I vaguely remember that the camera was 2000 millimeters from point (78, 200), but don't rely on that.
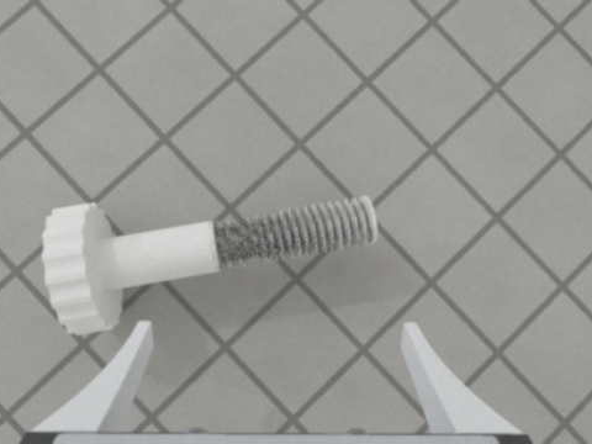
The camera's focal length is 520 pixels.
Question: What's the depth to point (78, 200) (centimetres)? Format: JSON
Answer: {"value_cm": 21.7}

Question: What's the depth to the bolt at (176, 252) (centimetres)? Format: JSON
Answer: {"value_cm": 18.6}

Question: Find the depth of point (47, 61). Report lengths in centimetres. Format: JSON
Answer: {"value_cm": 22}

